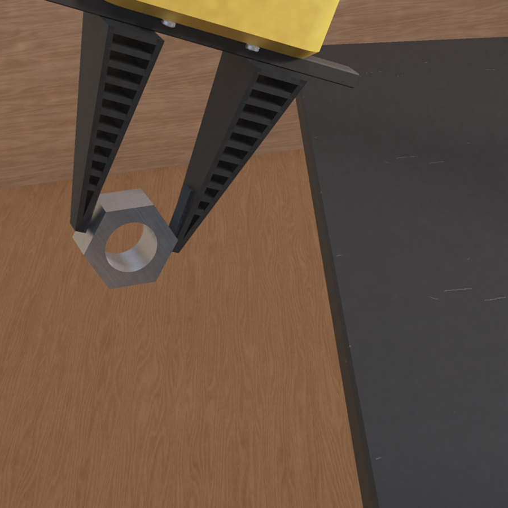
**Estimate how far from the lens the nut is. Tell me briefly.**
Approximately 54.4cm.

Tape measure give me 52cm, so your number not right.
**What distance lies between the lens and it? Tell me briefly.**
From what you told me, 52cm.

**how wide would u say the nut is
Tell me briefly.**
3.1cm

